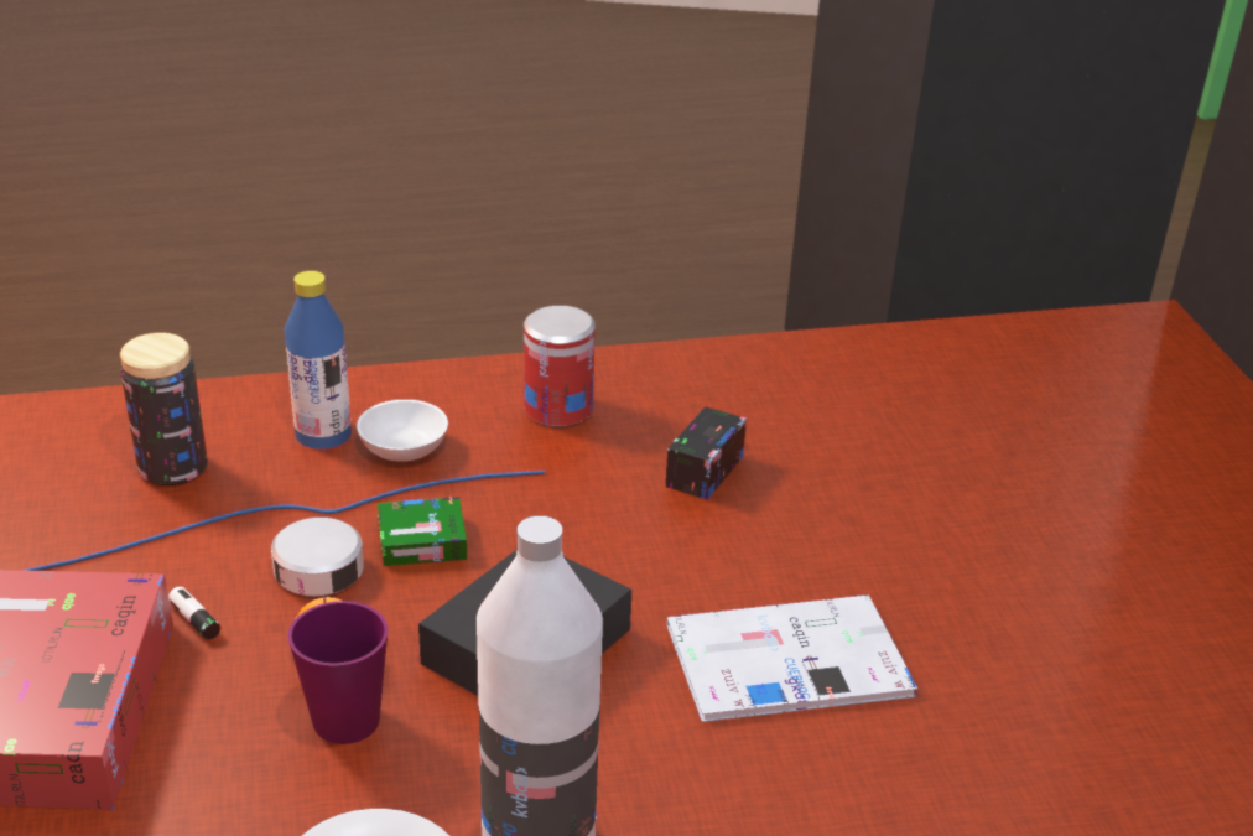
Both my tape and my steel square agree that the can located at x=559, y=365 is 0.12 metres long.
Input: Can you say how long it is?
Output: The answer is 0.12 metres.
